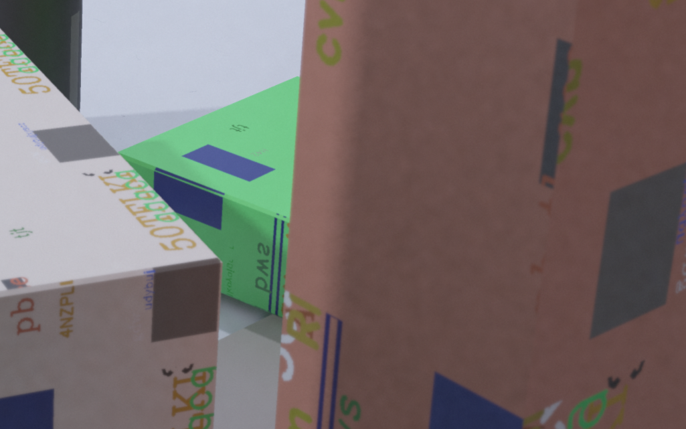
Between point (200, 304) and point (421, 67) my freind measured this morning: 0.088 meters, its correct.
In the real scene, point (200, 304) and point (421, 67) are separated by 0.088 meters, point to point.
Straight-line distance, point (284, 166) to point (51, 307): 0.164 meters.
